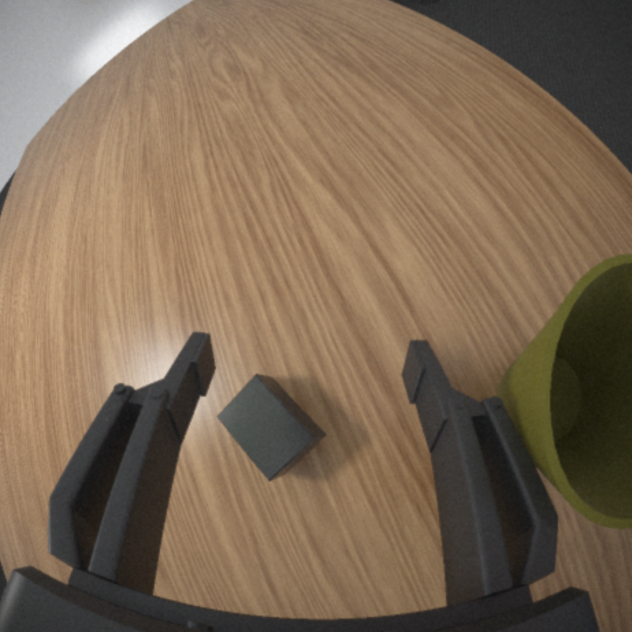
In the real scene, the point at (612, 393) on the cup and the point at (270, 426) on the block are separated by 181 millimetres, point to point.
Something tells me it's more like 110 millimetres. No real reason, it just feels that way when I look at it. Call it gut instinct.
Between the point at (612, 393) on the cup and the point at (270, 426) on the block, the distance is 181 millimetres.
